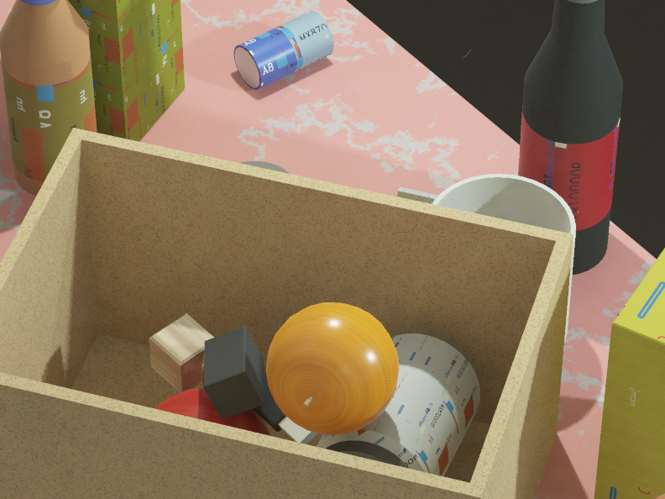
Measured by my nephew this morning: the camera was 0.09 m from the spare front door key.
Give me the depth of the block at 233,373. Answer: Its depth is about 1.6 m.
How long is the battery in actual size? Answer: Estimated 0.07 m.
